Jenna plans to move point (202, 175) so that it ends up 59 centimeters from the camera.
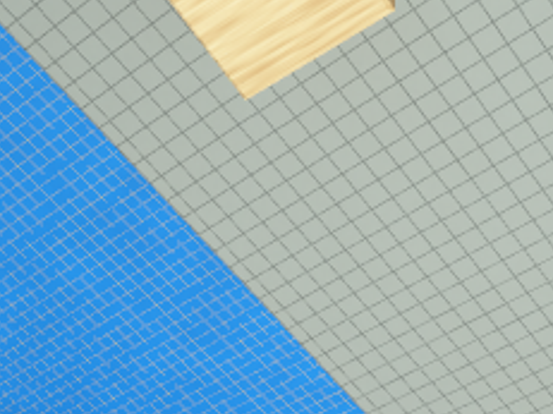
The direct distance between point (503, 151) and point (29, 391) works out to 114 centimeters.
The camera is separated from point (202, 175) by 33 centimeters.
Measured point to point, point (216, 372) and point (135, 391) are 12 centimeters apart.
